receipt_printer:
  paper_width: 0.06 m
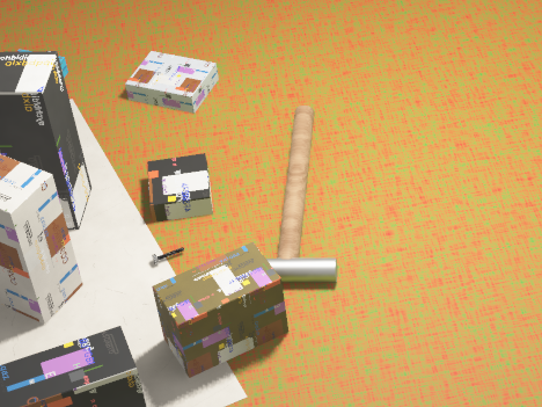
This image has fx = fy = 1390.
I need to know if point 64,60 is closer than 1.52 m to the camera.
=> nope
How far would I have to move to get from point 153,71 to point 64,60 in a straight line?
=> 0.13 m
